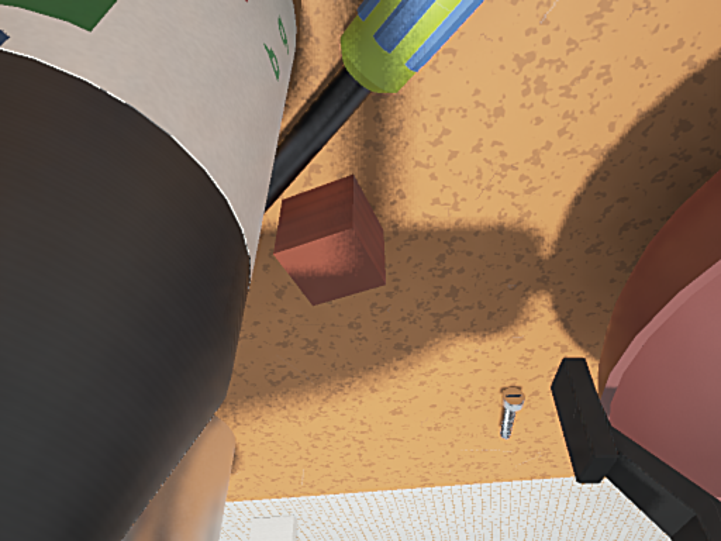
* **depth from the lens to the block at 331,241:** 13.9 centimetres
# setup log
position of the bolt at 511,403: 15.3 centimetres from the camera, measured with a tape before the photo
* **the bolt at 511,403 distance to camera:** 15.3 centimetres
